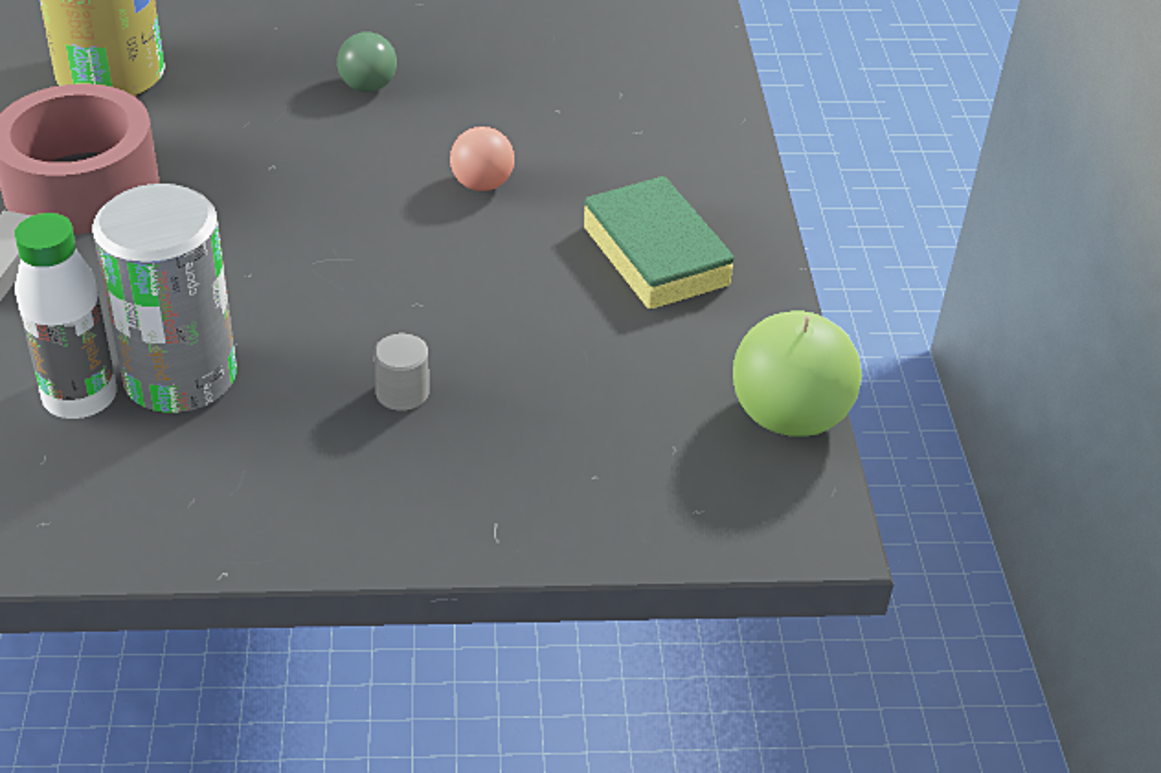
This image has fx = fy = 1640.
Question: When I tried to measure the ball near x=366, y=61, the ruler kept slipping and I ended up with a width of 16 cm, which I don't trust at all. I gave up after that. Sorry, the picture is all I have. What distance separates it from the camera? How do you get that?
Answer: Physical size: about 4.1 cm
Edges: (345, 41), (387, 83)
Apparent size = sqrt((387 - 345)^2 + (83 - 41)^2) = 59 px
Distance = focal length * physical size / apparent size = 1640 * 4.1 / 59 = 114.0 cm
